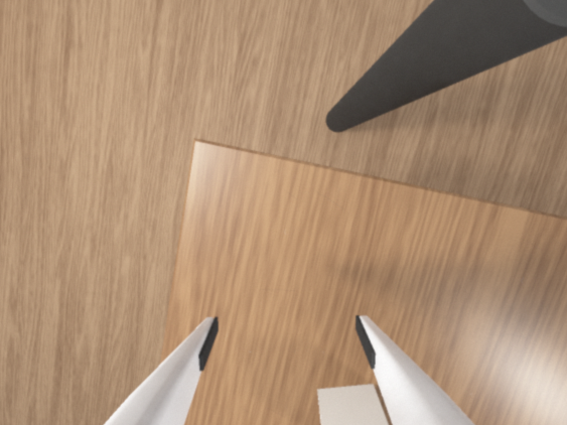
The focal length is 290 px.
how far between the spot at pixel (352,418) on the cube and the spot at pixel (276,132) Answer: Going straight from the spot at pixel (352,418) on the cube to the spot at pixel (276,132) covers 0.945 m.
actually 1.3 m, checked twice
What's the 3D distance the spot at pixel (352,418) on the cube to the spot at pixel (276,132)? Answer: The vector from the spot at pixel (352,418) on the cube to the spot at pixel (276,132) has a length of 1.3 m.
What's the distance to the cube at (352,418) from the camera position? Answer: The distance between the lens and the cube at (352,418) is 0.306 m.
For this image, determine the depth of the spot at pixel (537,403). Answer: The z-distance from the camera to the spot at pixel (537,403) is 0.349 m.
